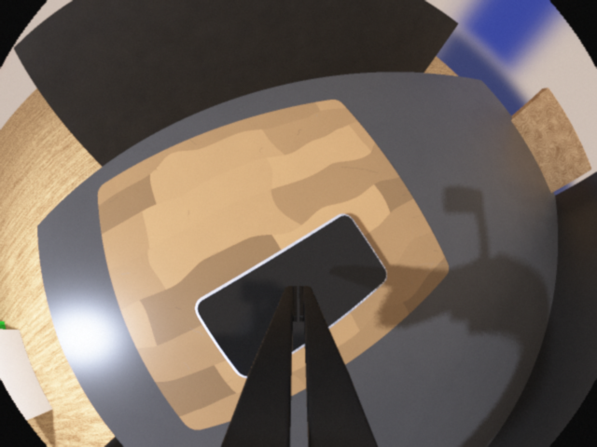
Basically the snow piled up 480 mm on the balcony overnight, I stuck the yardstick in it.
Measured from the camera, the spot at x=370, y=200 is 193 mm away.
